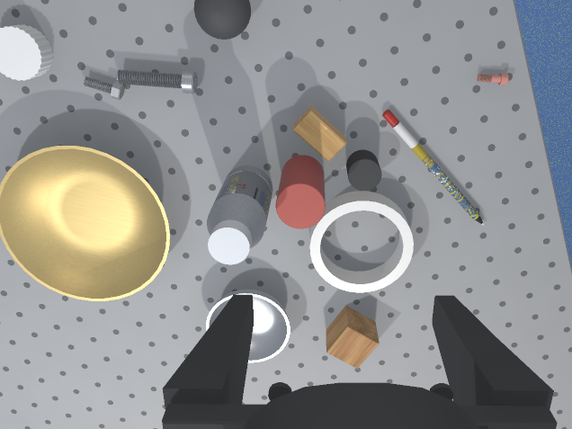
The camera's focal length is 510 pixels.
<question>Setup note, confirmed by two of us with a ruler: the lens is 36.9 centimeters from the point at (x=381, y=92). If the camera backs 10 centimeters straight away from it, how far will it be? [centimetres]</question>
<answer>It works out to 46.9 centimeters.</answer>
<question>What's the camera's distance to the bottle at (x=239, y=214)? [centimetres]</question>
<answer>That's 32.7 centimeters.</answer>
